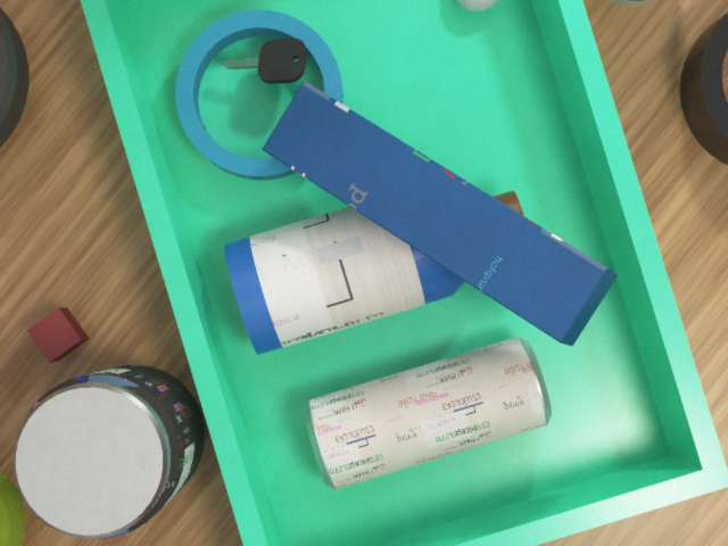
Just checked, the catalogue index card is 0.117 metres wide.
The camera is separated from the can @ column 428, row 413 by 0.718 metres.
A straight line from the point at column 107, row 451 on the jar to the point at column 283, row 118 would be 0.199 metres long.
